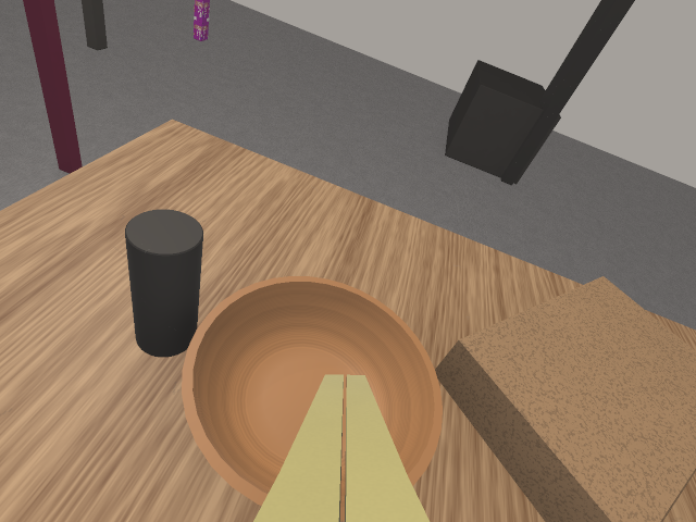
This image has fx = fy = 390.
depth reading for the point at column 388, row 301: 20 cm
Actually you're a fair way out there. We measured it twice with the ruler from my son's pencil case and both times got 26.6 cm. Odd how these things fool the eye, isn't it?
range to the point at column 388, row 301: 26.6 cm
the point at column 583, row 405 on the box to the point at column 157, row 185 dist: 30.2 cm
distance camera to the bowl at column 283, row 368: 20 cm
